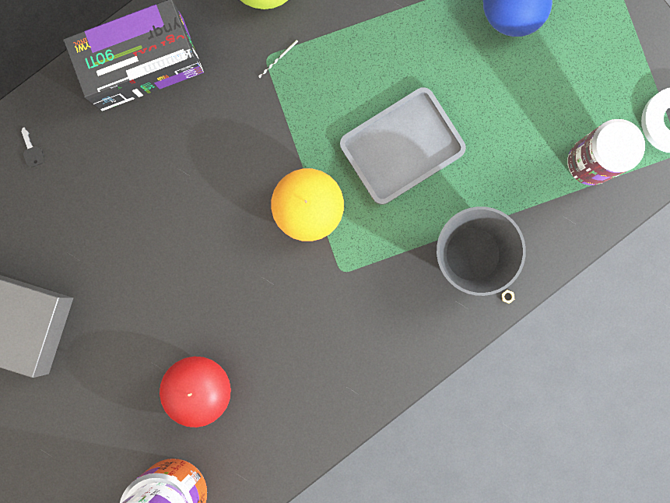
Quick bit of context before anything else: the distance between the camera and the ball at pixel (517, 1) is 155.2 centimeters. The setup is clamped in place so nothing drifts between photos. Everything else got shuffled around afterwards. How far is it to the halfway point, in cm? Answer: 77.6 centimeters
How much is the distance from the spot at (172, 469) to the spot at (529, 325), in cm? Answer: 119.1 centimeters
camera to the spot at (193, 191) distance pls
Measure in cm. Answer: 164.7 centimeters
